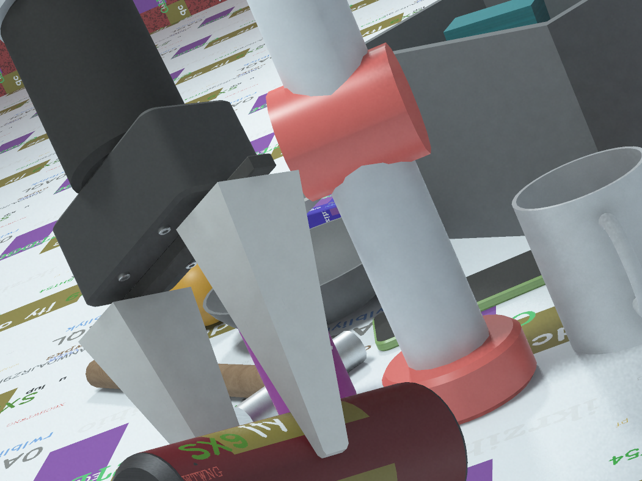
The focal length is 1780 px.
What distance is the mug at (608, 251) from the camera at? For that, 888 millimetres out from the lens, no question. The range from the camera to the mug at (608, 251) is 888 millimetres.
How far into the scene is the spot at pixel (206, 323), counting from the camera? The range from the camera to the spot at pixel (206, 323) is 1258 millimetres.
